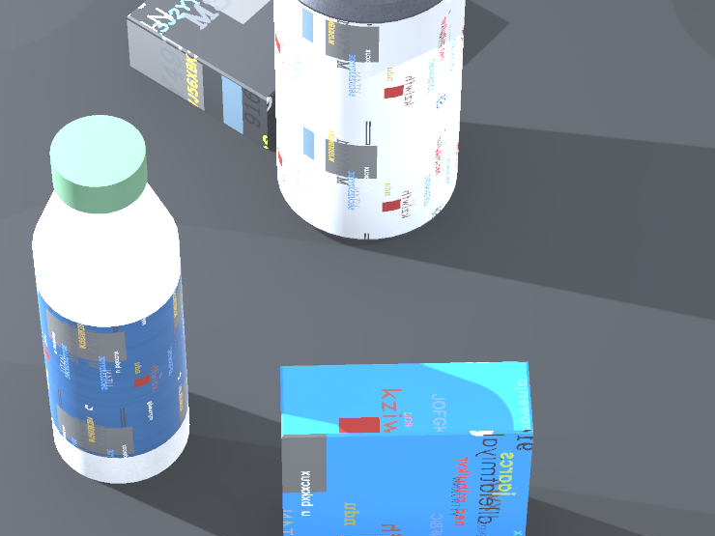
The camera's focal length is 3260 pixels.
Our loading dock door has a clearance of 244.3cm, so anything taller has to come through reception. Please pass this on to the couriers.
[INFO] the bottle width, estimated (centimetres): 4.7
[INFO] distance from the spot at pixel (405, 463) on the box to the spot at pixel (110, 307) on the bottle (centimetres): 10.7
